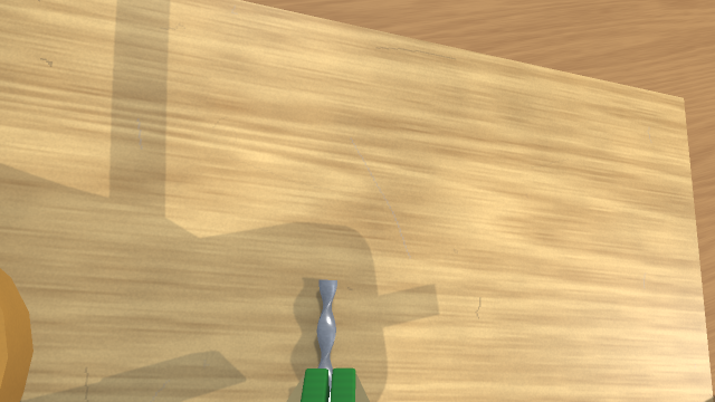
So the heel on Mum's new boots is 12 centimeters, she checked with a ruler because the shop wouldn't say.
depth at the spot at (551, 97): 21.8 centimeters
